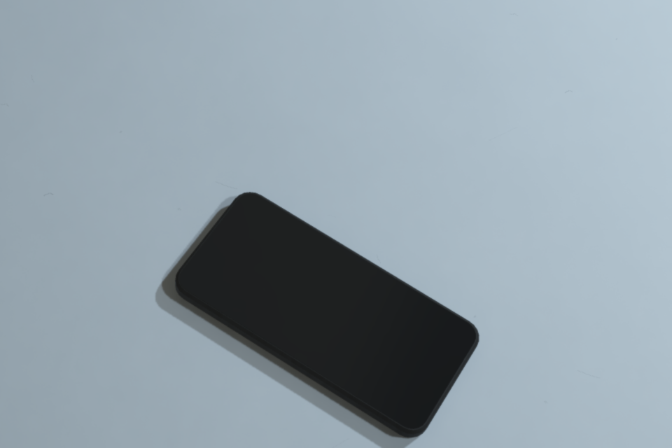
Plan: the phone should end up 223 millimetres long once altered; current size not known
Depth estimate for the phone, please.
604 millimetres

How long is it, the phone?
141 millimetres

